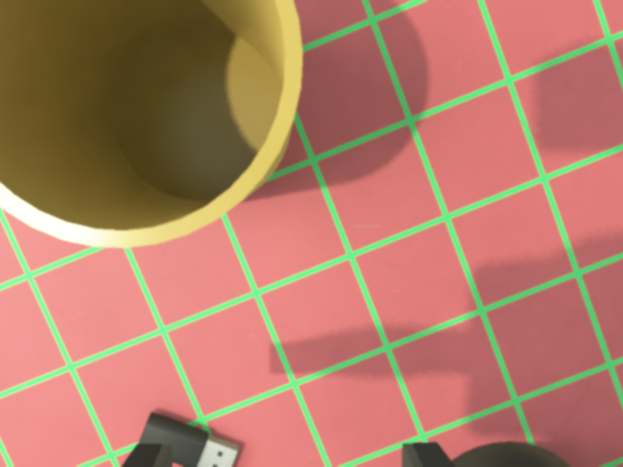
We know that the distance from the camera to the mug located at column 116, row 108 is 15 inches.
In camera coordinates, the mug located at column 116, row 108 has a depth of 15 inches.
